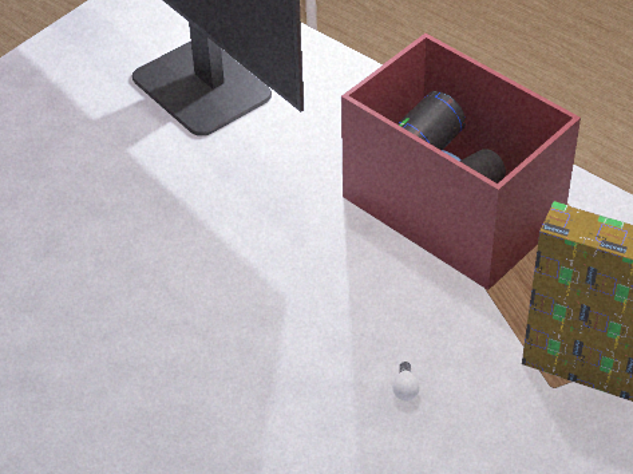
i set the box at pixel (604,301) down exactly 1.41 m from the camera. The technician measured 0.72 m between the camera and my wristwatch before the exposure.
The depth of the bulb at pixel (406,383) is 1.5 m.
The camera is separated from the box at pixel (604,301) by 1.41 m.
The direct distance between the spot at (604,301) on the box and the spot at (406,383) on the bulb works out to 0.24 m.
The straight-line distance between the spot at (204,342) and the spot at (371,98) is 0.36 m.
